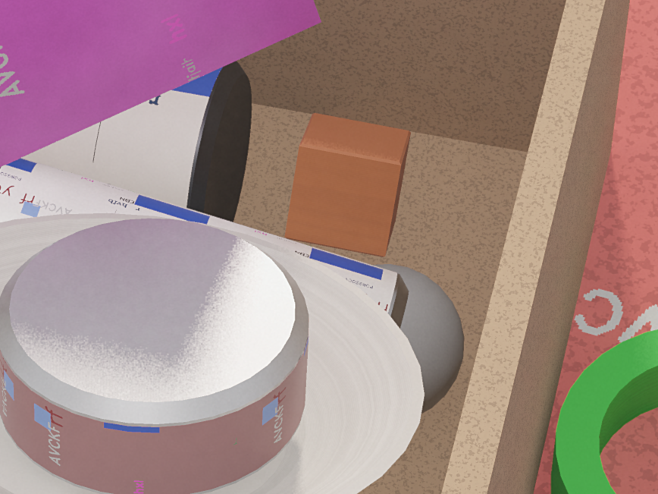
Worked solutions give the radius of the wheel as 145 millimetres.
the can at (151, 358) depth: 728 millimetres
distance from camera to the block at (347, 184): 838 millimetres
